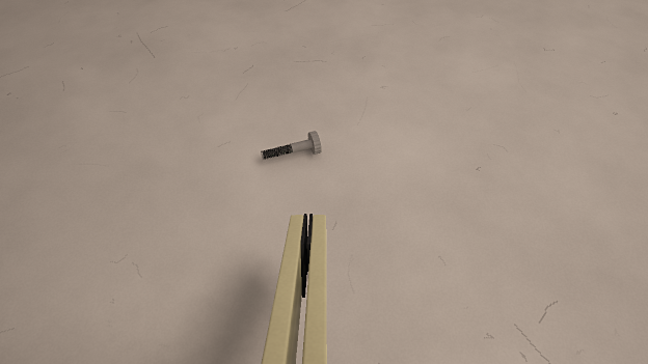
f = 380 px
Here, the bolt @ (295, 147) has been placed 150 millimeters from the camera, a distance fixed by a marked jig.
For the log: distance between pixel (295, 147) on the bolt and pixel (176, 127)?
About 56 millimeters
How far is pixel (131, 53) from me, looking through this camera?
About 200 millimeters
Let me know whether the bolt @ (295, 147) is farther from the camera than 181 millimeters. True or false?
False
